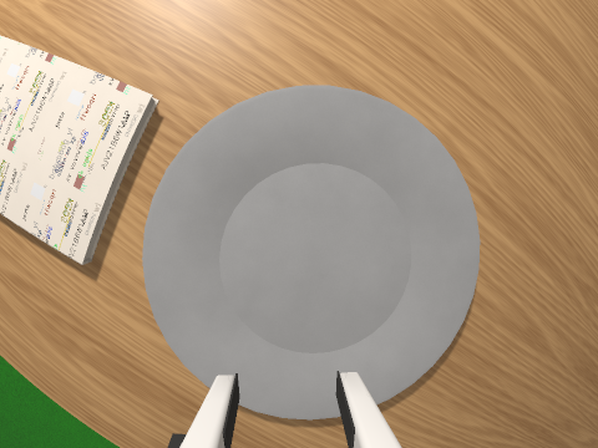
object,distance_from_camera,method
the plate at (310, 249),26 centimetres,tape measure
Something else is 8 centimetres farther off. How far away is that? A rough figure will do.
34 centimetres
